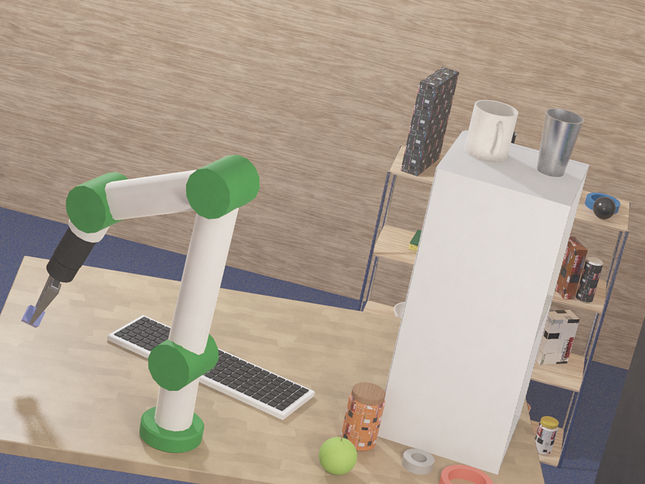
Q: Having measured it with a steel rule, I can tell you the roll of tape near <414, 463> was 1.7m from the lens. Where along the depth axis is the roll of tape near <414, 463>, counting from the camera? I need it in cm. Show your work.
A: Depth = 170.0 cm (from the question)
So the depth is 170.0 cm.
